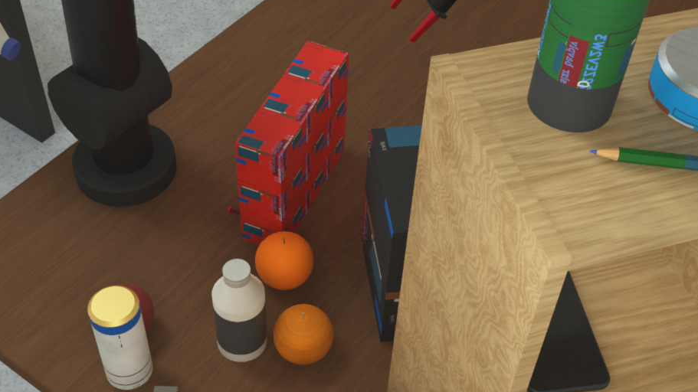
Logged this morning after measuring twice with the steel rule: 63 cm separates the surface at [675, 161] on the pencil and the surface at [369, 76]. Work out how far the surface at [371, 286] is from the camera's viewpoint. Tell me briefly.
85.5 cm.

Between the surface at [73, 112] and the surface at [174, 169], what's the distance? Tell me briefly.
I get 12.6 cm.

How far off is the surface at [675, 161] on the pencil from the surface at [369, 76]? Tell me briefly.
That's given as 63 cm.

